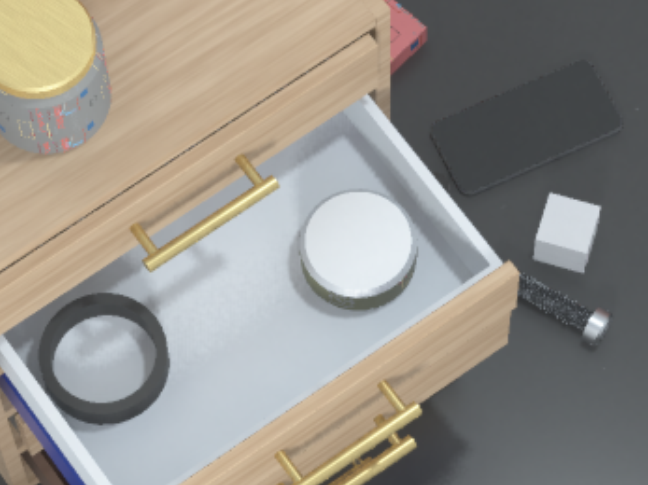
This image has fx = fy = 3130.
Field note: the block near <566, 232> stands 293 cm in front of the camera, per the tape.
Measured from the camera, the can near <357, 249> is 260 cm away.
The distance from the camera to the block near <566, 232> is 293 cm.
